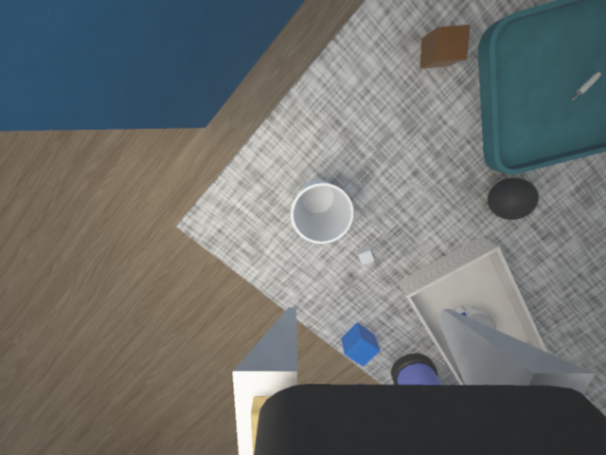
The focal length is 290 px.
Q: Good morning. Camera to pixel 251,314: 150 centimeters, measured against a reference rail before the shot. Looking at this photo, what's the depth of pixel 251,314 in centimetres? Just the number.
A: 150
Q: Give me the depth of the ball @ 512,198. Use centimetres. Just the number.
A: 41.9
